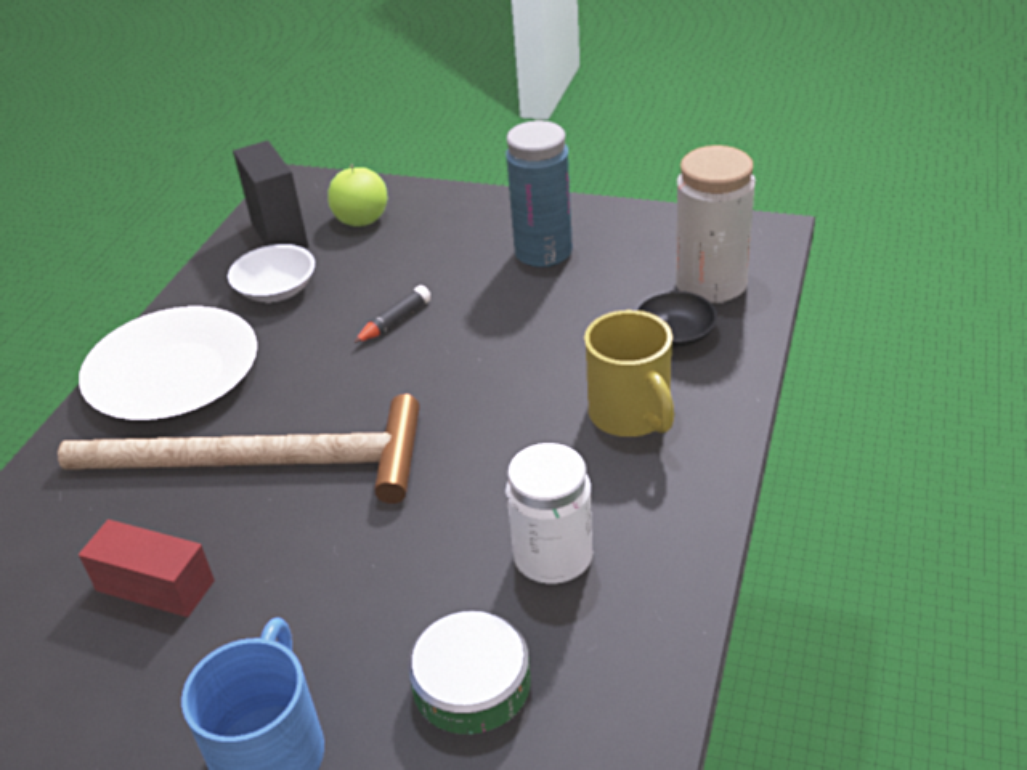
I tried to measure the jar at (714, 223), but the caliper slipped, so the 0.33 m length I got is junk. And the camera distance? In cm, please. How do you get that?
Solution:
True span: about 15.2 cm
Edges: (712, 302), (716, 146)
Apparent span = sqrt((716 - 712)^2 + (302 - 146)^2) = 156 px
Focal length: about 1140 px
Depth = focal length * true span / apparent span = 1140 * 15.2 / 156 = 111.1 cm
